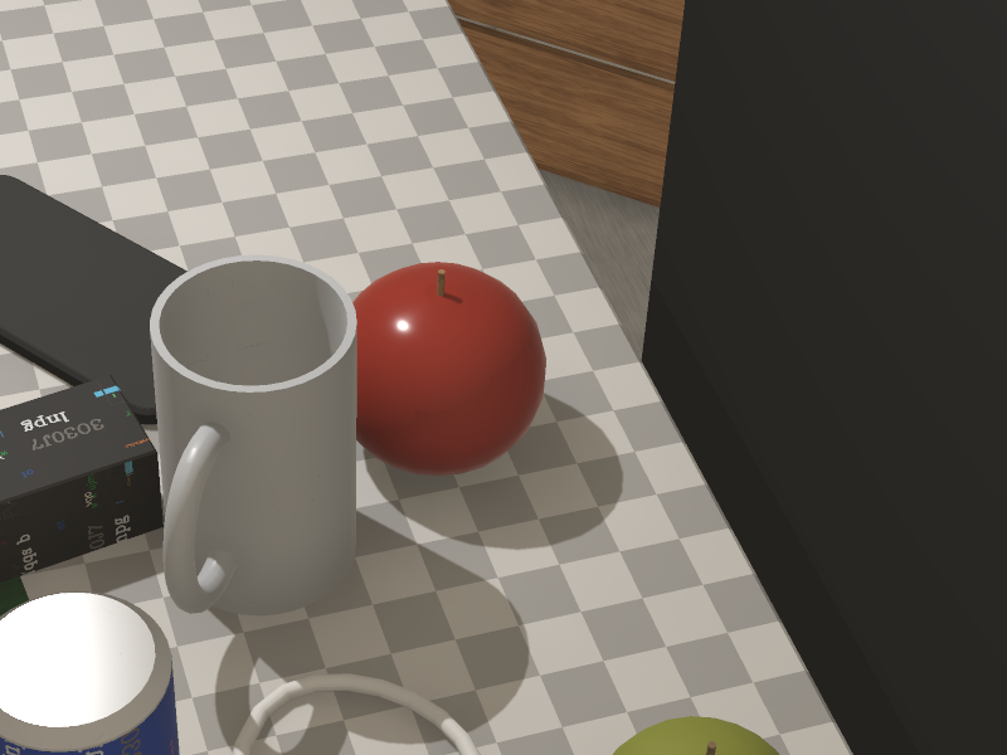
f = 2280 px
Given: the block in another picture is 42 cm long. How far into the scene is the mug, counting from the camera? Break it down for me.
Real size ≈ 12.3 cm
Endpoints: (253, 256), (253, 614)
Size in the image = 614 − 256 = 358 px
Depth = focal length × real size / size in the image = 2280 × 12.3 / 358 = 78.3 cm
